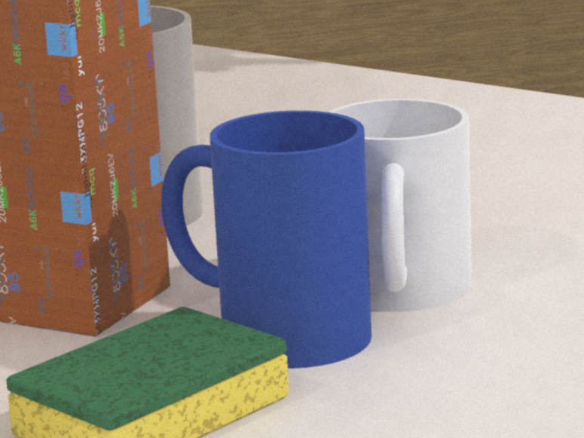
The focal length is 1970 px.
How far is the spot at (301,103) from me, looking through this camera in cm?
126.6 cm
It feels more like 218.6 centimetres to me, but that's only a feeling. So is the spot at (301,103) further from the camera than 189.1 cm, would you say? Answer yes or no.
no
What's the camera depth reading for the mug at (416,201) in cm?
90.1 cm
